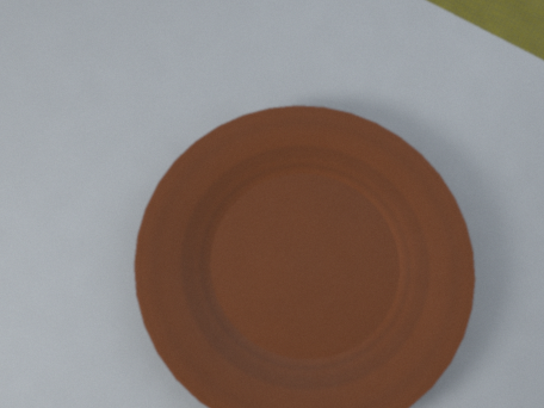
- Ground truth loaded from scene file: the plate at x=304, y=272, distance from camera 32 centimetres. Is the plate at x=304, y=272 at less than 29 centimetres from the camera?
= no
